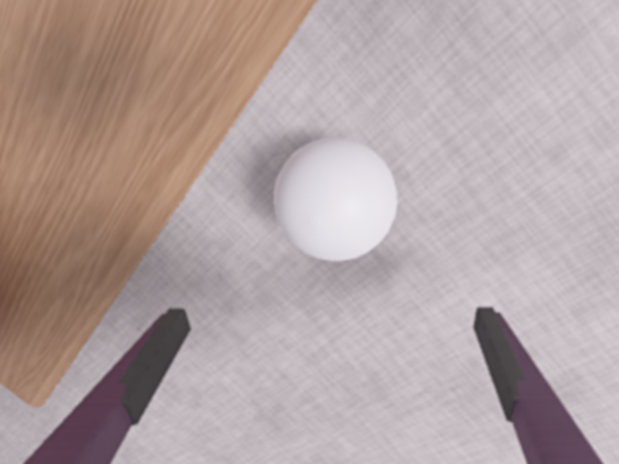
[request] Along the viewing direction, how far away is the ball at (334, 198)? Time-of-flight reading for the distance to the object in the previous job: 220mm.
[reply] about 114mm
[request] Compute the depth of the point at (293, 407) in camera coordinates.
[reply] about 219mm
